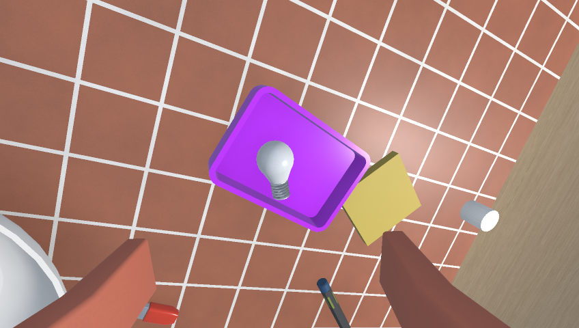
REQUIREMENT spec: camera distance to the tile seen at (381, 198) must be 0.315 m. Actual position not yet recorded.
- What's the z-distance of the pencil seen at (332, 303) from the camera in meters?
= 0.277
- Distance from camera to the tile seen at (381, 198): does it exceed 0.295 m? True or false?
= false
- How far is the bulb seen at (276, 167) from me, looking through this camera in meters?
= 0.19
